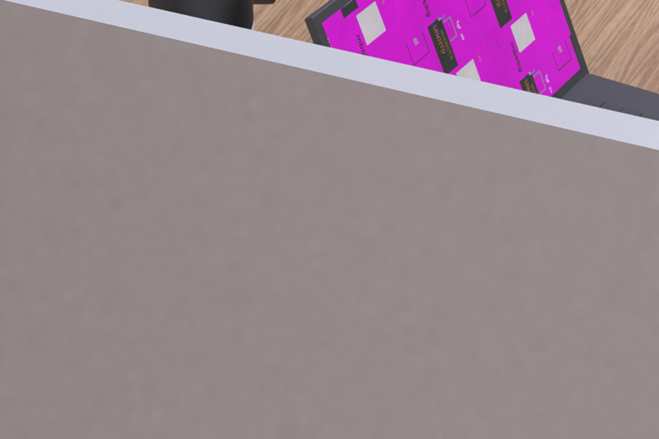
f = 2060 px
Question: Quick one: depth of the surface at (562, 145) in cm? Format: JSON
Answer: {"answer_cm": 79}

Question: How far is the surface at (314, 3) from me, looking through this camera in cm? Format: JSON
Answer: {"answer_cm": 209.7}

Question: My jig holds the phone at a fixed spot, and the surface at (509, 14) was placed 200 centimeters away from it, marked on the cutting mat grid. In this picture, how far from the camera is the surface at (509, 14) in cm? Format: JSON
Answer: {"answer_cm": 200}

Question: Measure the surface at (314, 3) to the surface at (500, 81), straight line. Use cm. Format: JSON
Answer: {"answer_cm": 34.8}

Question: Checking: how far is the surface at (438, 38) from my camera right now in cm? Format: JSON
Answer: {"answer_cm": 190.7}

